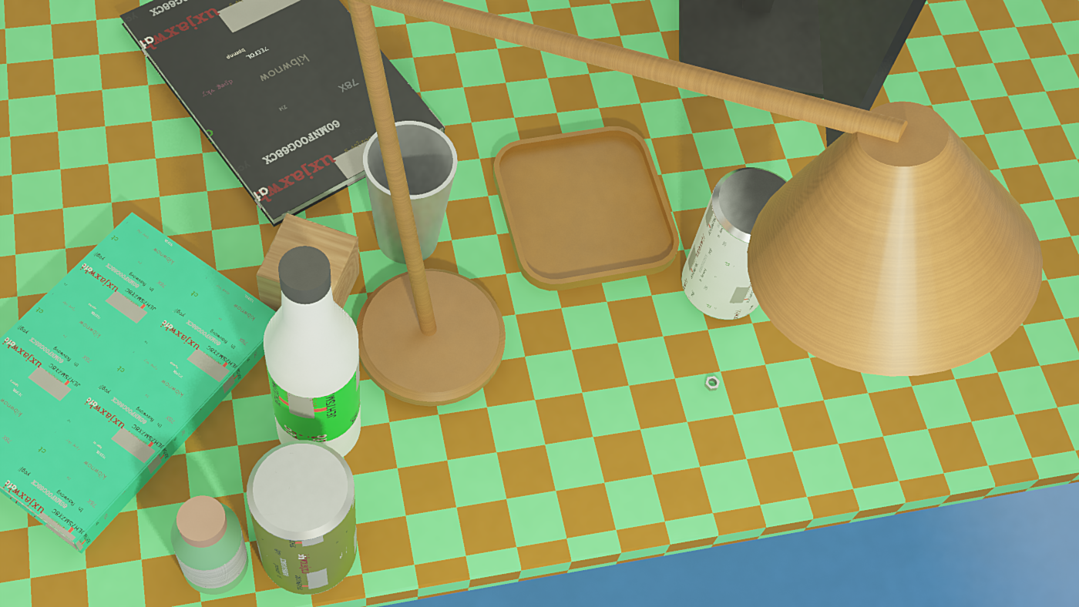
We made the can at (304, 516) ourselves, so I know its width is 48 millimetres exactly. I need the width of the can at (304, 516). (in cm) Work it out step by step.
True span = 4.8 cm, as given
Answer: 4.8 cm
